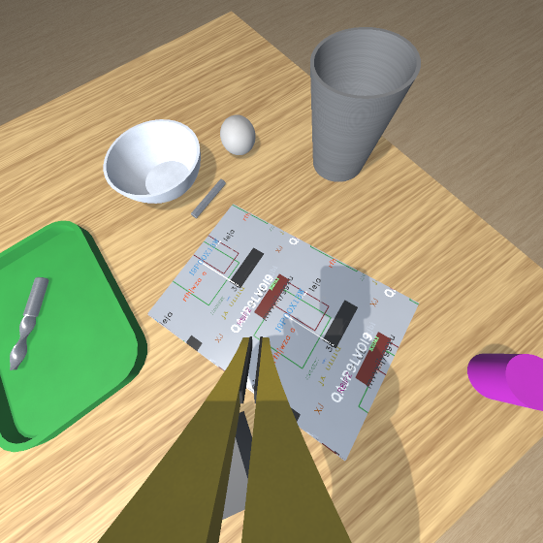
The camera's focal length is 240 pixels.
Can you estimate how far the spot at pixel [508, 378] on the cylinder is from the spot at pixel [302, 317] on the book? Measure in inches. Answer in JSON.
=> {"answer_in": 5.7}
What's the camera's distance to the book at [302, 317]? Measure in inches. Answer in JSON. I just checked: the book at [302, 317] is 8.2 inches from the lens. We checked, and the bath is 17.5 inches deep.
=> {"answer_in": 8.2}
